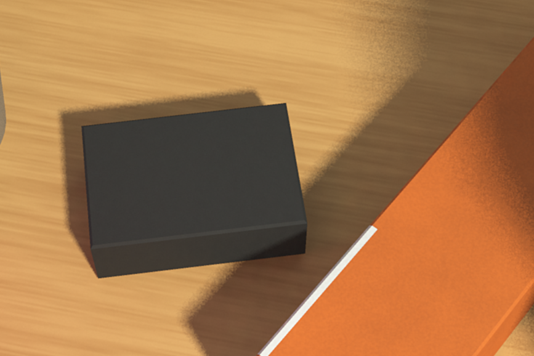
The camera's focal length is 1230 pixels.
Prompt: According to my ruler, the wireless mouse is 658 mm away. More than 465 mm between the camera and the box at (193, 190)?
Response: no

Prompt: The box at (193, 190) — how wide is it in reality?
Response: 63 mm

